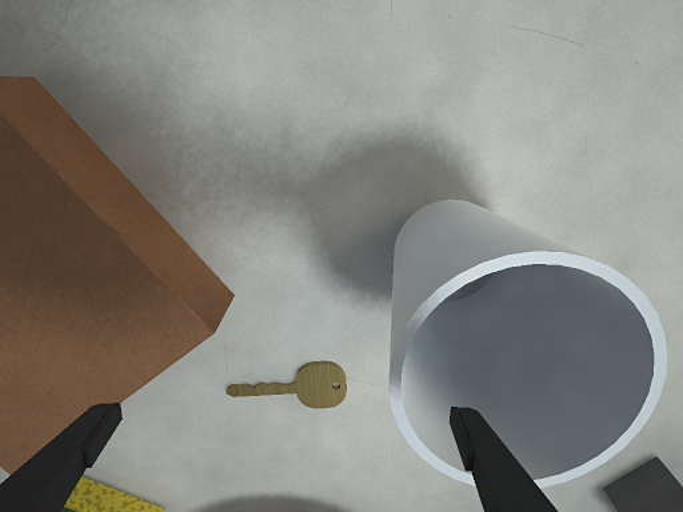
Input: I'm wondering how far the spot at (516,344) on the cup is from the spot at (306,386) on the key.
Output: around 10.1 cm
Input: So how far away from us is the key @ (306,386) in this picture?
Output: around 23.3 cm
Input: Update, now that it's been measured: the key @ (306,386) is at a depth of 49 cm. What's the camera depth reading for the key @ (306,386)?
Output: 49 cm
